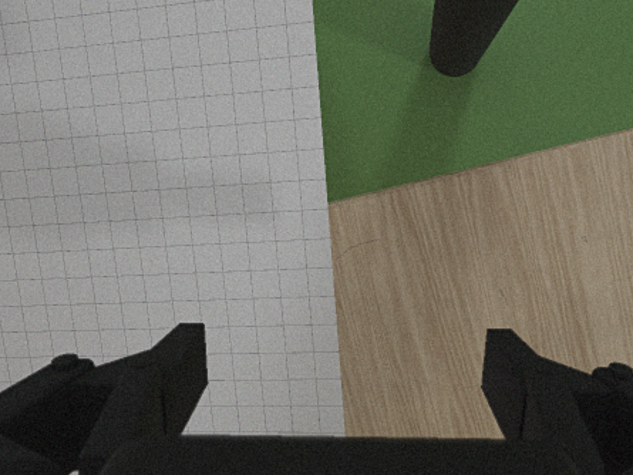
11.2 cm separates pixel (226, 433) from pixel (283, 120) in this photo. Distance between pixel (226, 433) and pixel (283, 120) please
11.2 cm
